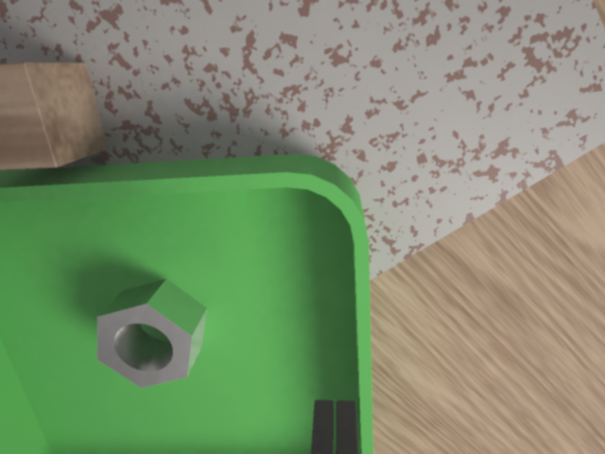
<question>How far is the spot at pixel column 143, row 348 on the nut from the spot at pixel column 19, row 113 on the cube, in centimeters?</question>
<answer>10.7cm</answer>
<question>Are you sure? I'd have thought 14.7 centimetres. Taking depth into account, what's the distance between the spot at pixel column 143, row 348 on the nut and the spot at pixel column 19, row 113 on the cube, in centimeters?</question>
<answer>10.7cm</answer>
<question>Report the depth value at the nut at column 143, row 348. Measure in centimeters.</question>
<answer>18.3cm</answer>
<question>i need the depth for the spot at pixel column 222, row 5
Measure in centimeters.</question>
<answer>13.8cm</answer>
